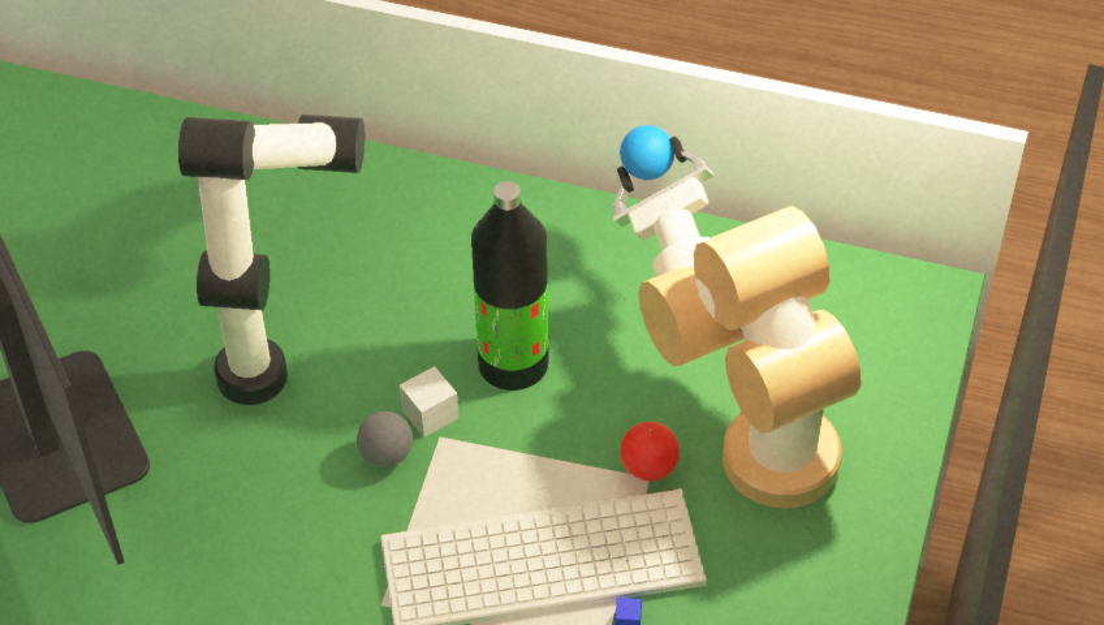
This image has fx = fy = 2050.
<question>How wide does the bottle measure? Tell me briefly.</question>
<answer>Around 0.09 m across.</answer>
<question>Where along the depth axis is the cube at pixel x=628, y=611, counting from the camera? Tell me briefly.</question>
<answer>Somewhere near 2.3 m.</answer>
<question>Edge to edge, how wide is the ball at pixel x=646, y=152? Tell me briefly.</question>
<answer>0.06 m</answer>
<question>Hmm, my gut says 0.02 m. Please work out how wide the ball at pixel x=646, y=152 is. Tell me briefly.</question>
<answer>roughly 0.06 m</answer>
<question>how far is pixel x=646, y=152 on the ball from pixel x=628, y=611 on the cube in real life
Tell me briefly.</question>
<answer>Approximately 0.55 m.</answer>
